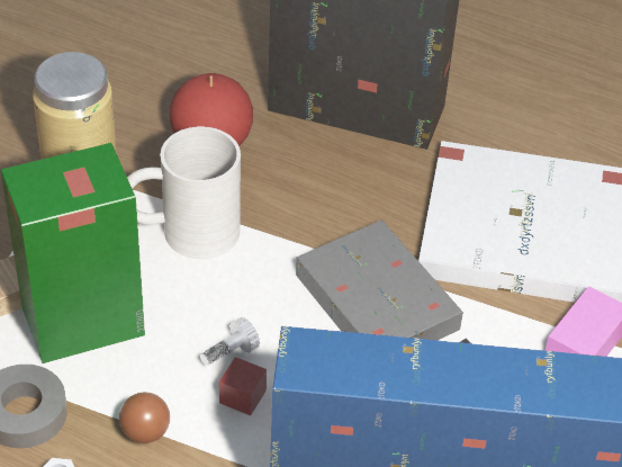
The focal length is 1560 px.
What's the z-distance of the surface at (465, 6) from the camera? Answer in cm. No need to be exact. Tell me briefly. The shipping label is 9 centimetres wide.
Maybe 159 centimetres.
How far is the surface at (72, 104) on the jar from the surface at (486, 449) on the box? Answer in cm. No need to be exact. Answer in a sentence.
That's roughly 48 centimetres.
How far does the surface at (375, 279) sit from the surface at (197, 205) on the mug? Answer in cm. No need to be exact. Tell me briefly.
Close to 16 centimetres.
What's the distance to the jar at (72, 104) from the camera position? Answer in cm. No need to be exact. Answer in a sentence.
That's 130 centimetres.
